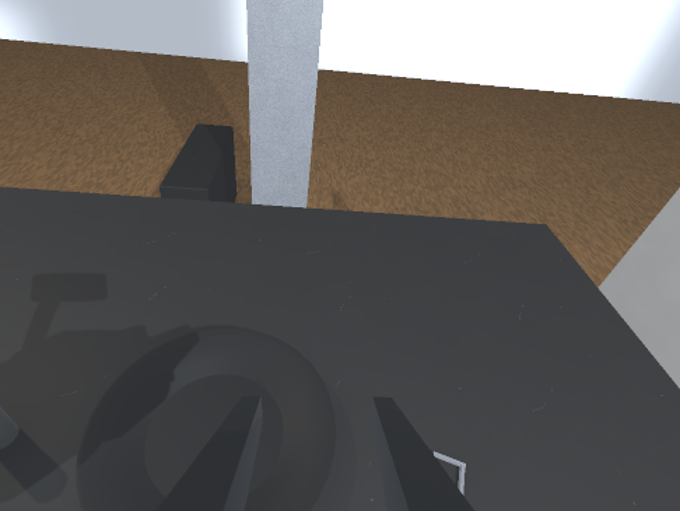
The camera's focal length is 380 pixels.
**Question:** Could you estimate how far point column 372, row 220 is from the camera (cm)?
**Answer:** 56.7 cm

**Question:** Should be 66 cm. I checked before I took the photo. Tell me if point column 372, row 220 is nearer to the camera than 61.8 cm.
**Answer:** No

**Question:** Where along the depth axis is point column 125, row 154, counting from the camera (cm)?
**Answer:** 251 cm

